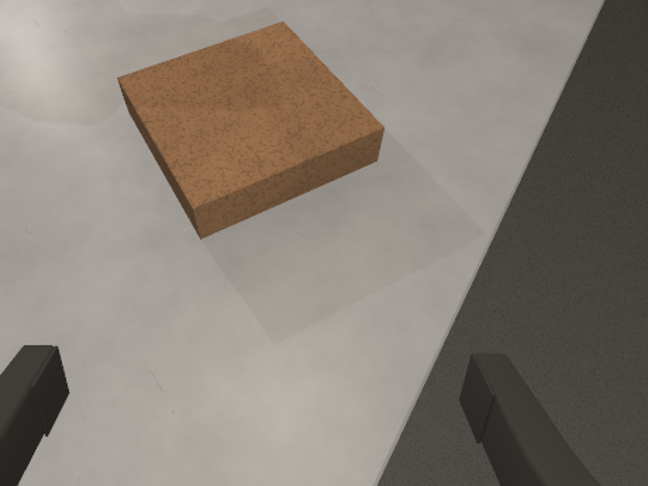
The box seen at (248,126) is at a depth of 14 inches.
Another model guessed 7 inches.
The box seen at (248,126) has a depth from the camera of 14 inches.
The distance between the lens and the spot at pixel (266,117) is 14 inches.
